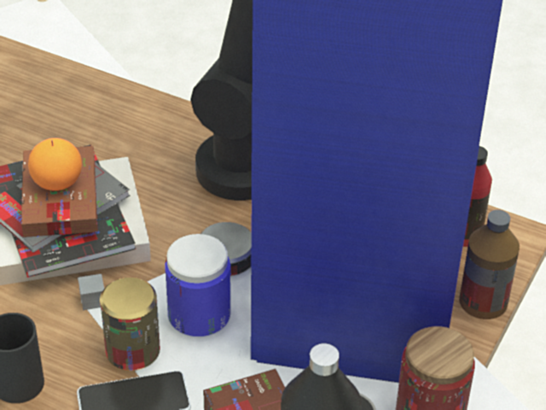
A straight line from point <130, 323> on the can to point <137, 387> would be 0.1 meters long.
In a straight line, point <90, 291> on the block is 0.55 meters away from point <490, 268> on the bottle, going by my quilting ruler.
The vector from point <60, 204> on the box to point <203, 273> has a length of 0.27 meters.
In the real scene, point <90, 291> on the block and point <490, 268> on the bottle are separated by 0.55 meters, point to point.
